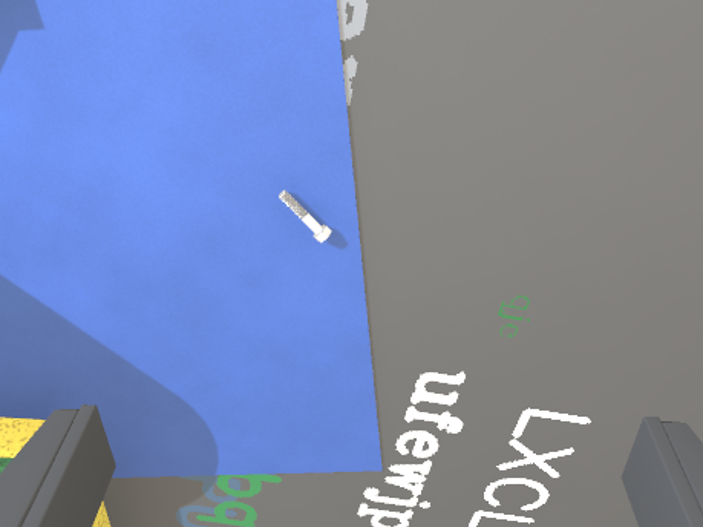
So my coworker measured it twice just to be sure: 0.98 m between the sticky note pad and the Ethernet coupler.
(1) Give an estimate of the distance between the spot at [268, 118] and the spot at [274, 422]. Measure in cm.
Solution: 11.8 cm
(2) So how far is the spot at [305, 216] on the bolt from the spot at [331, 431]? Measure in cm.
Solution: 9.5 cm
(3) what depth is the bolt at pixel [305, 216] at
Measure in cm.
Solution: 19.7 cm
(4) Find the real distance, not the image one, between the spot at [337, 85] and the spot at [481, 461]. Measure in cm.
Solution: 15.7 cm
